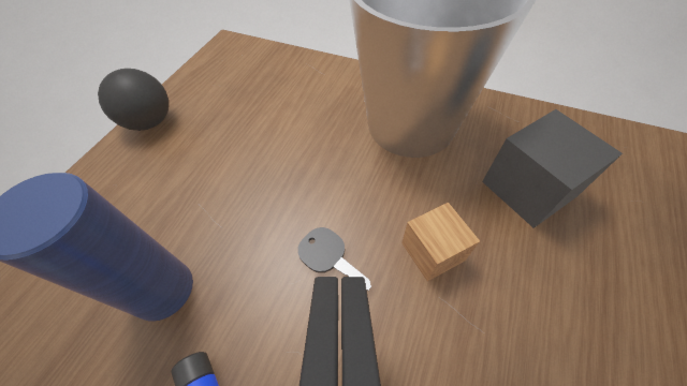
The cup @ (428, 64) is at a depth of 15 cm.
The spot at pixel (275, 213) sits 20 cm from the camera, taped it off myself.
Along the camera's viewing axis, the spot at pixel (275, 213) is 20 cm out.
